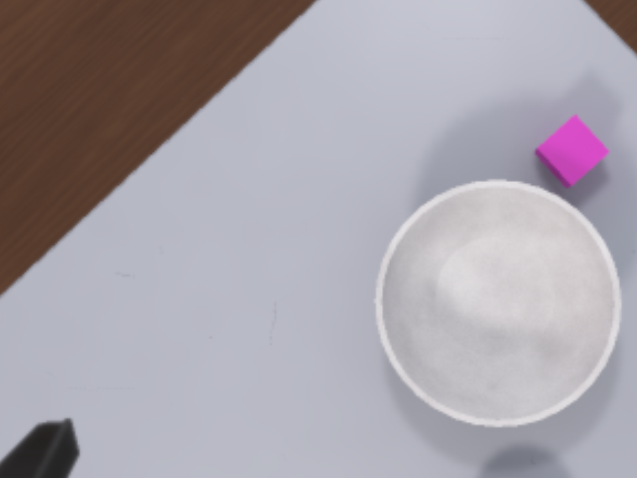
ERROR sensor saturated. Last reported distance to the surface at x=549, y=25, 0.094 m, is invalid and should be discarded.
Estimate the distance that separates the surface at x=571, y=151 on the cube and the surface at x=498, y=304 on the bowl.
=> 0.085 m
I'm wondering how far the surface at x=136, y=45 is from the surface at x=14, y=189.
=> 0.271 m
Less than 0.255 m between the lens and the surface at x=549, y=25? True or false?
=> false
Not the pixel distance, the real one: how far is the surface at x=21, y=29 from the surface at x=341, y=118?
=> 1.001 m
